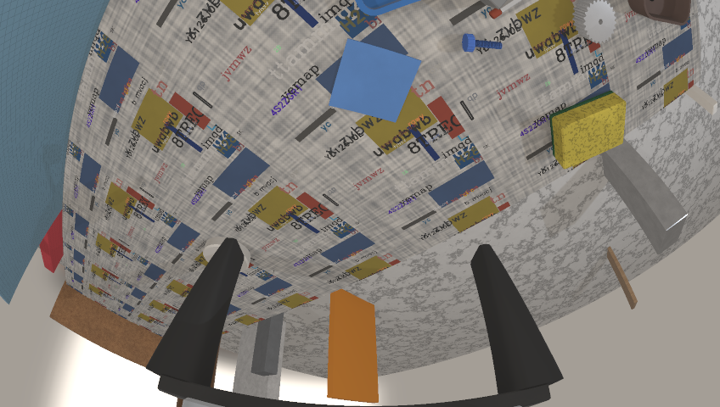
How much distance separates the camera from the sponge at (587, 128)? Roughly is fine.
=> ~11 inches
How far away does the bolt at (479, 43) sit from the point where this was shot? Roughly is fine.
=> ~10 inches
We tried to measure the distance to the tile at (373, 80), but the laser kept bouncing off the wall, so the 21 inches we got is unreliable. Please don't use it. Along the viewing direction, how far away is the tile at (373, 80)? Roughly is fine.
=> ~11 inches
